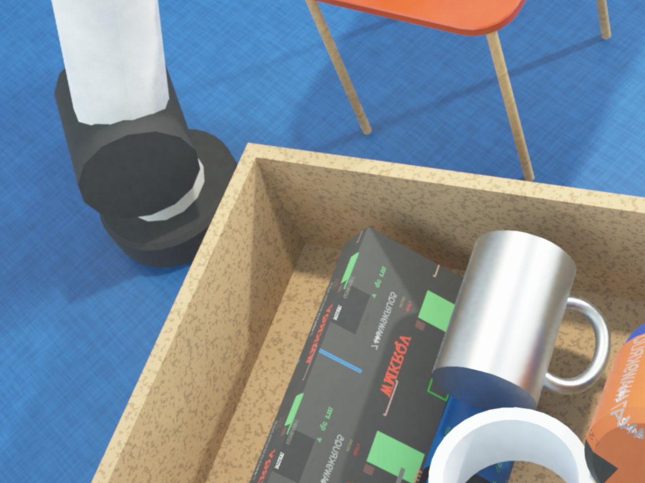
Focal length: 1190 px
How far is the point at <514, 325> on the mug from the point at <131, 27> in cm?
31.9 centimetres
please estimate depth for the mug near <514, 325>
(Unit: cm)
70.6 centimetres
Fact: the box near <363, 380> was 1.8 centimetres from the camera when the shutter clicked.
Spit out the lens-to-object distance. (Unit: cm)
1.8 centimetres can't be right. It looks like about 77.4 centimetres.
